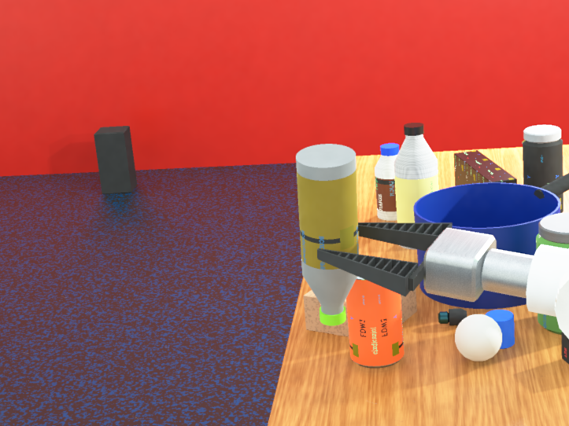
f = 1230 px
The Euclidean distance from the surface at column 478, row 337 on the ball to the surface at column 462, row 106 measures 10.2 feet.
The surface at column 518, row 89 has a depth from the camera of 14.5 feet.
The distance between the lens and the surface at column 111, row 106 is 15.3 feet.
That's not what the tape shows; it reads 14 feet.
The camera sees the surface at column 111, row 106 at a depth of 14 feet.
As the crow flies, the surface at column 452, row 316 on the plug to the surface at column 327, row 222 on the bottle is 1 foot.
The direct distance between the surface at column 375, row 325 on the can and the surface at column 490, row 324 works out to 0.4 feet.
